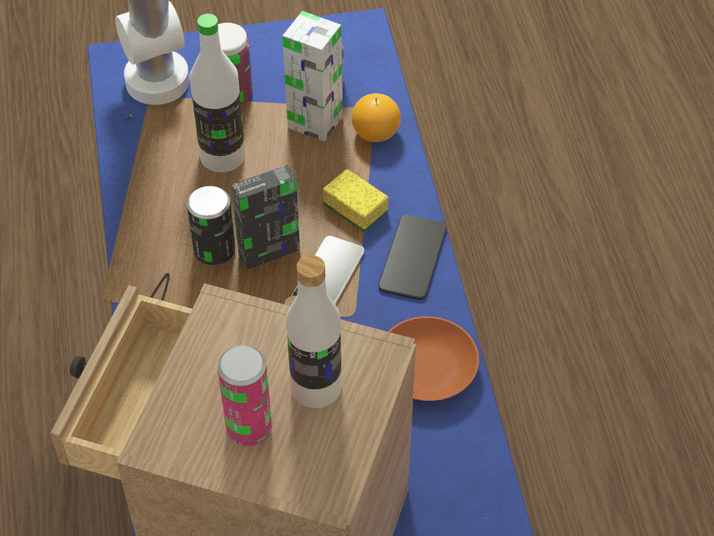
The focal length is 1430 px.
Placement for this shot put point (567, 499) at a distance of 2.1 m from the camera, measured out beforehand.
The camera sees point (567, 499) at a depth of 2.1 m.
